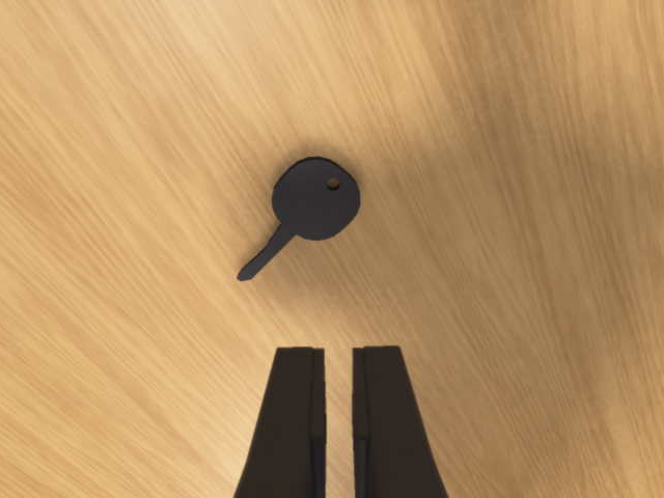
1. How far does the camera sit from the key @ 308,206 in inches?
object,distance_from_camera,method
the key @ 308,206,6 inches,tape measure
6 inches
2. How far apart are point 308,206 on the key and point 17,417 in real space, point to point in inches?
5.9 inches
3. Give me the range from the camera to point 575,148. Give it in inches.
5.9 inches
